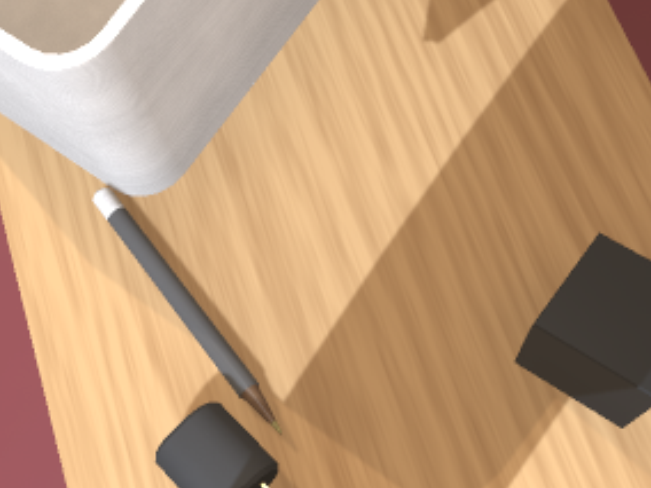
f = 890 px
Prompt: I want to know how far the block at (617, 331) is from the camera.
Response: 26.4 centimetres

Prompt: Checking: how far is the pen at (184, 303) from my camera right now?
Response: 31.7 centimetres

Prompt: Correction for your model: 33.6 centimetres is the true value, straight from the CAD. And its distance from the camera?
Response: 33.6 centimetres

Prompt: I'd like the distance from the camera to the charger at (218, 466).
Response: 29.4 centimetres

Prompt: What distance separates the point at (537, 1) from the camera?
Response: 37.9 centimetres

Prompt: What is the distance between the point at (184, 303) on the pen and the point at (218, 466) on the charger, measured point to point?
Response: 6.9 centimetres

